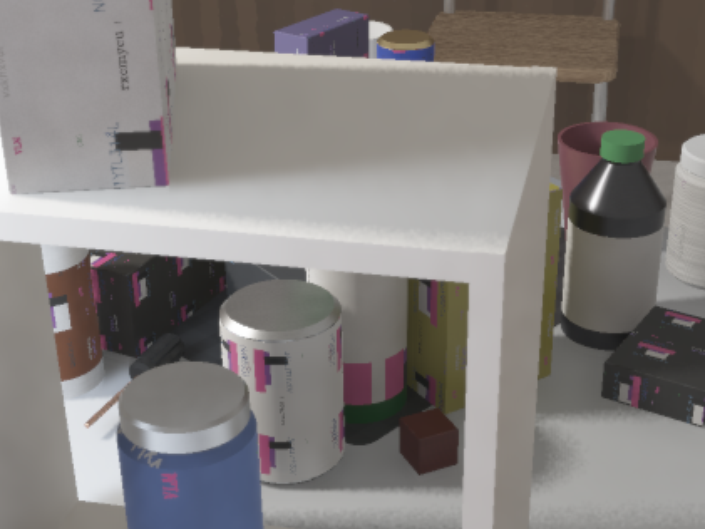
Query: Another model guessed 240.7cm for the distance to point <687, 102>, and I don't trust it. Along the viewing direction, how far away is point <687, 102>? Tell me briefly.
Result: That's 335.4cm.
